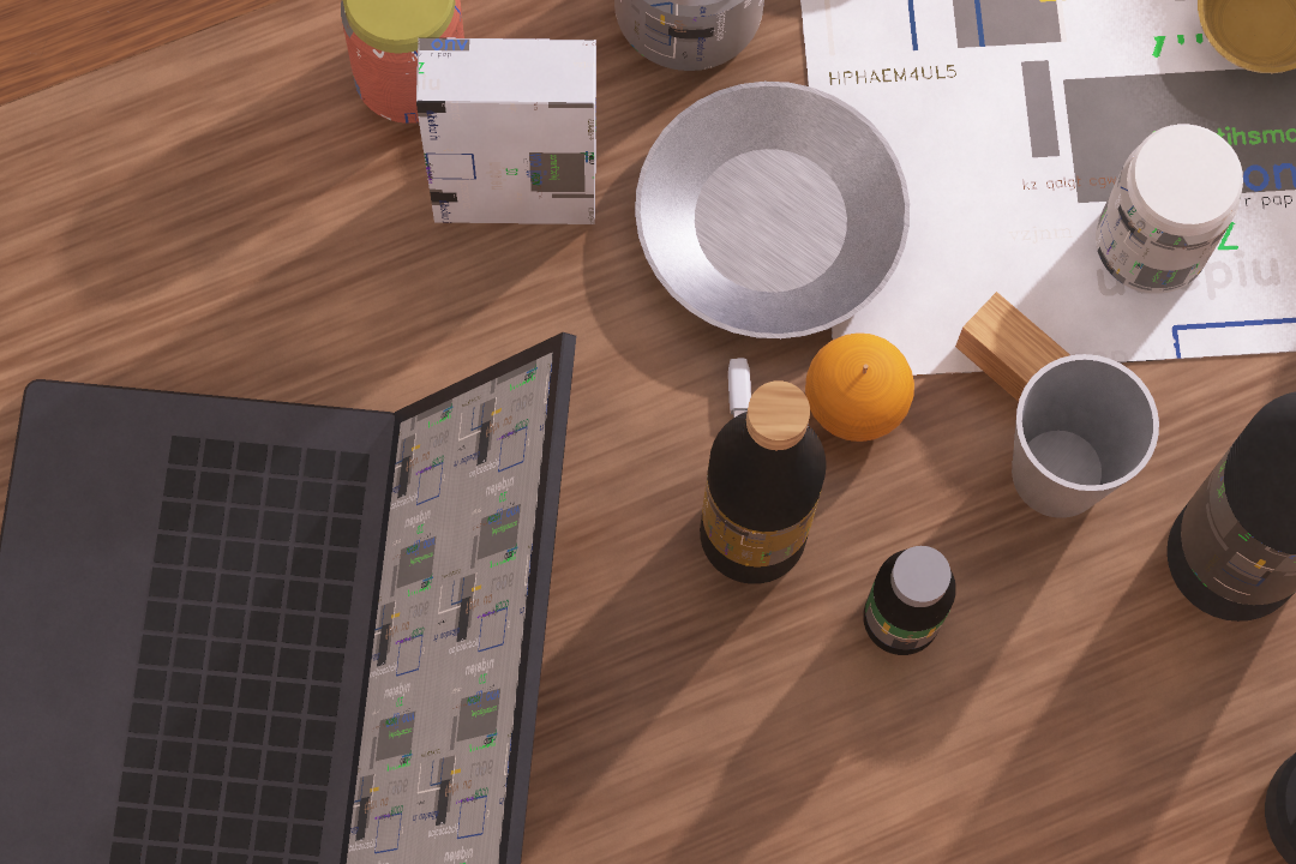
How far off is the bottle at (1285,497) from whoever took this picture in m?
1.4 m.
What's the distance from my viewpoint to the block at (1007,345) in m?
1.6 m.
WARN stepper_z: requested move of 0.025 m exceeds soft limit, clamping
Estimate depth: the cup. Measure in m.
1.6 m.
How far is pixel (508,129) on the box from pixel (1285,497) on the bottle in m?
0.4 m.
